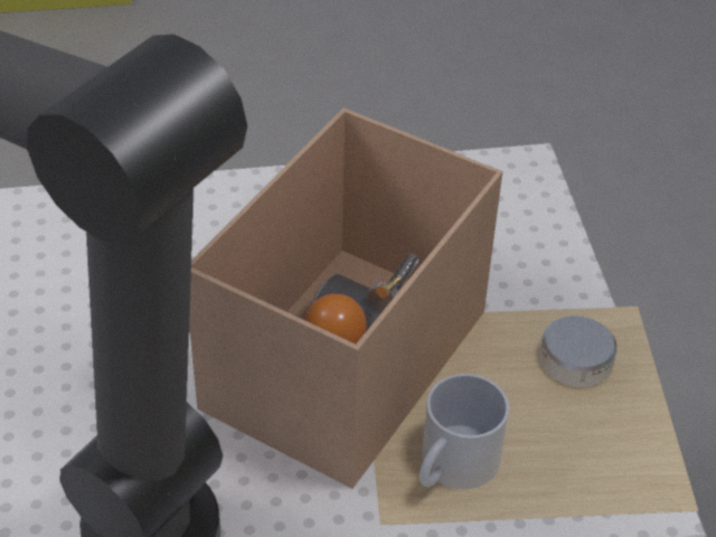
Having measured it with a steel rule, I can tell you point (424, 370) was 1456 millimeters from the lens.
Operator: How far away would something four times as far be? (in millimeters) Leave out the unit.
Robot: 5824
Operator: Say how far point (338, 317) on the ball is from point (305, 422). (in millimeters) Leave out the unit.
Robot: 122
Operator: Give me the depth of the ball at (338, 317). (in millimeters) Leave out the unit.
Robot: 1414
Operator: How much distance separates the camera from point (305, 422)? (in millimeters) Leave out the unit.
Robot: 1363
